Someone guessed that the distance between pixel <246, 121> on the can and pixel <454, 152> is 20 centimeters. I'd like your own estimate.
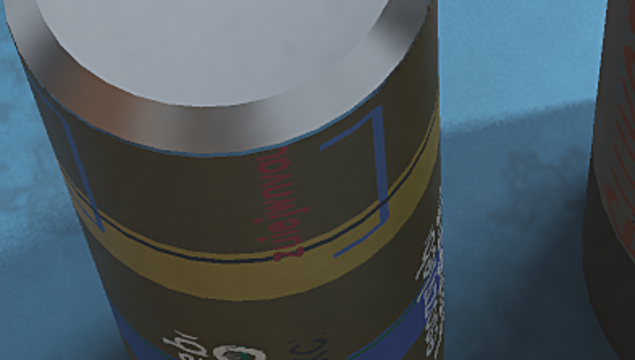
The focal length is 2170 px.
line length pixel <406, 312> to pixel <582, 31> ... 10.5 centimeters
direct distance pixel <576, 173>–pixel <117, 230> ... 13.2 centimeters
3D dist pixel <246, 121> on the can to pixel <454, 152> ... 14.9 centimeters
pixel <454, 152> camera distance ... 39.7 centimeters
